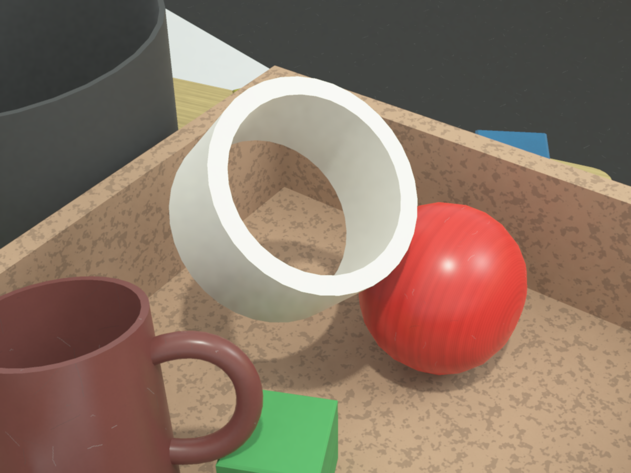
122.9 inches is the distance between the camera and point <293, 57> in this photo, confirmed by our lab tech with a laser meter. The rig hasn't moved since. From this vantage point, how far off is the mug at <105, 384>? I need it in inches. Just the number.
14
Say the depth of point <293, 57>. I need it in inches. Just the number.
122.9
